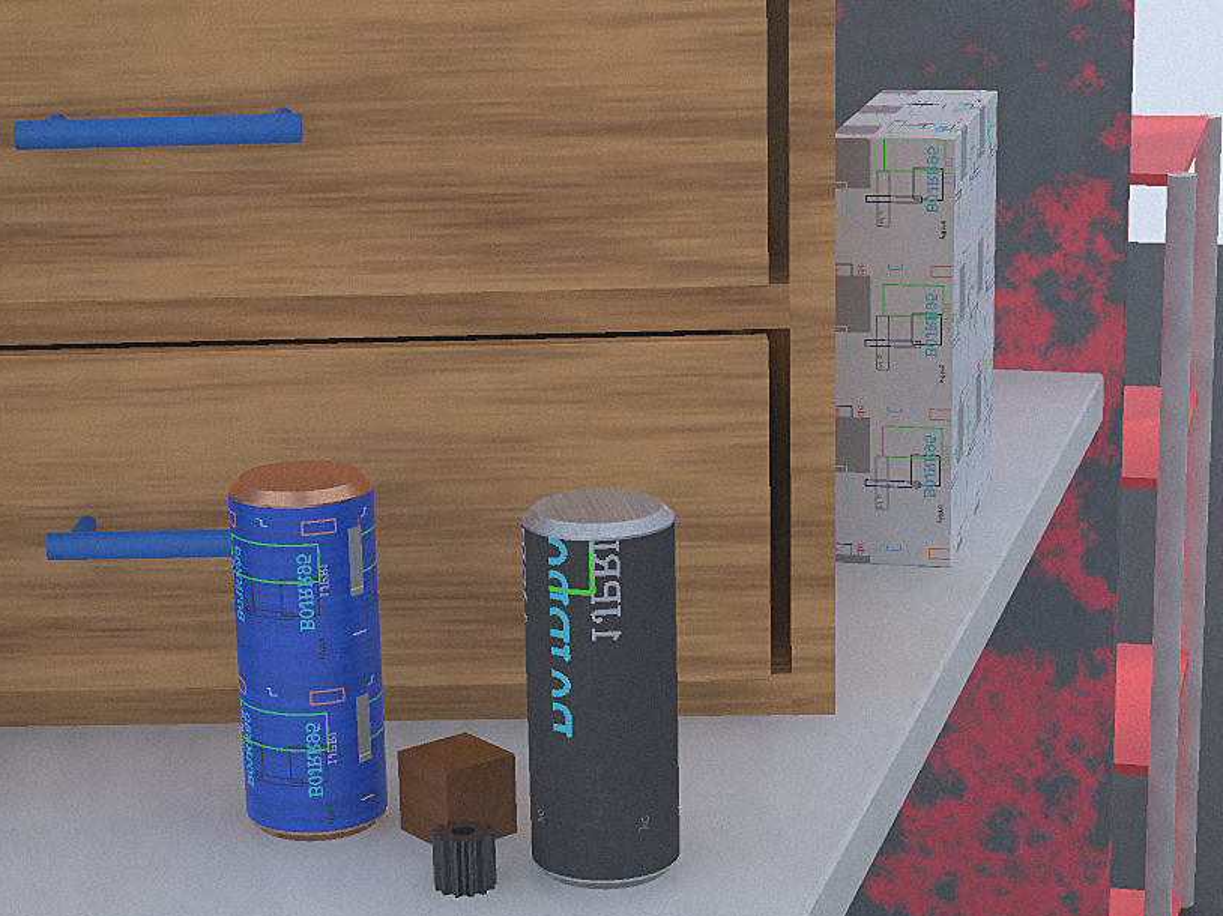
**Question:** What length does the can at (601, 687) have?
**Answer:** 14 cm

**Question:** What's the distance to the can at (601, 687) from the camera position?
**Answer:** 101.2 cm

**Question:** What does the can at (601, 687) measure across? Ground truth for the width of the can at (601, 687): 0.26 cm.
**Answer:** About 5.2 cm, going by the photo. Is 0.26 cm a typo?

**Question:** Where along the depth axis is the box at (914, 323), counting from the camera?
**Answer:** 136.9 cm

